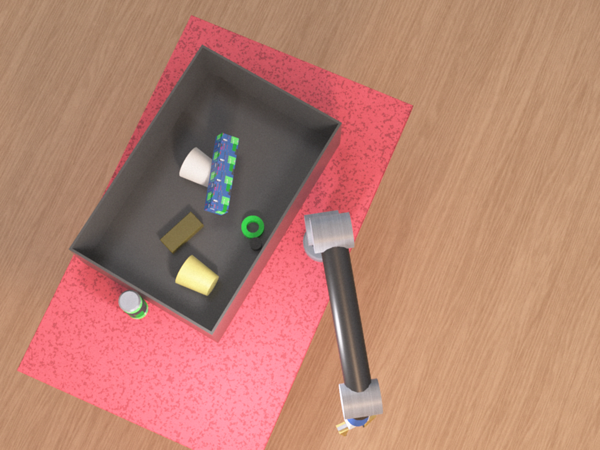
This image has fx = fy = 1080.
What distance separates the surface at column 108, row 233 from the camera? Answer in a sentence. The surface at column 108, row 233 sits about 2.74 meters away.
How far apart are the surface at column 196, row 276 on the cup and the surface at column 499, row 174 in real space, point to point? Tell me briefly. Just about 1.2 meters.
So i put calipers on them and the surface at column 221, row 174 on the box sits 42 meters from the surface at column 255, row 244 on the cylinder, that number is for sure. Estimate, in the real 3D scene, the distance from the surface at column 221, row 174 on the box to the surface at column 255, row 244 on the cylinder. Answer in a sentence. 42 meters can't be right. It looks like about 0.2 meters.
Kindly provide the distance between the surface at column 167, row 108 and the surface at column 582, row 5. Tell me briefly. Close to 1.58 meters.
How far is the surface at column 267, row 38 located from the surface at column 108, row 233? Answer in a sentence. The distance is about 1.07 meters.
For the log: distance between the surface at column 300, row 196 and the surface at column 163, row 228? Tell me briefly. Somewhere around 0.37 meters.
